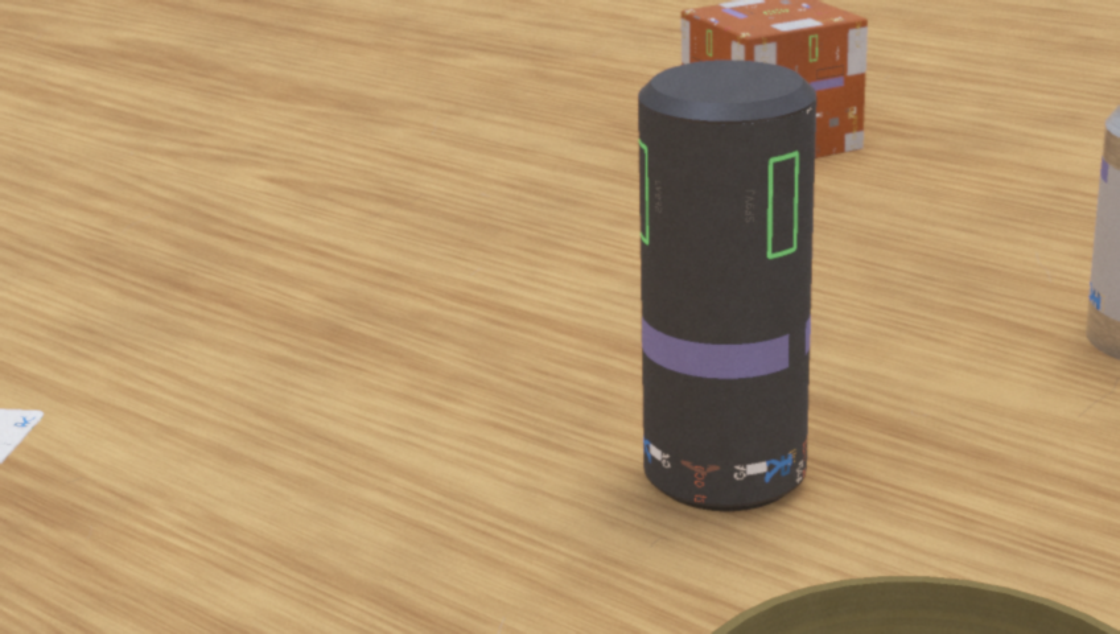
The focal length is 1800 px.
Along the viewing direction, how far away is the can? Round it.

~21 inches

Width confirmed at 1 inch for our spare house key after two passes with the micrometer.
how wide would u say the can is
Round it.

~2 inches

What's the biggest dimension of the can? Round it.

~5 inches

